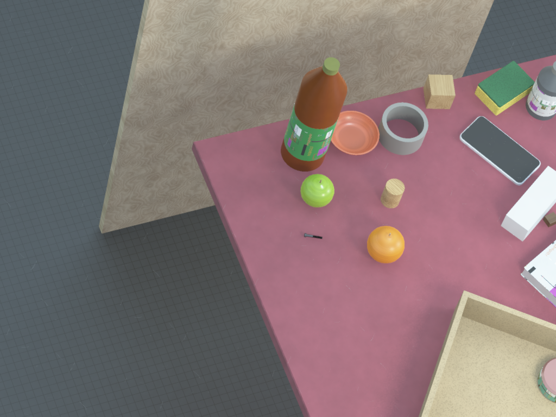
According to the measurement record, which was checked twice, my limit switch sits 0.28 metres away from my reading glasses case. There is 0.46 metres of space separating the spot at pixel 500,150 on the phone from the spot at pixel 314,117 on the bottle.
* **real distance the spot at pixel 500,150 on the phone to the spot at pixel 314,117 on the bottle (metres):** 0.46
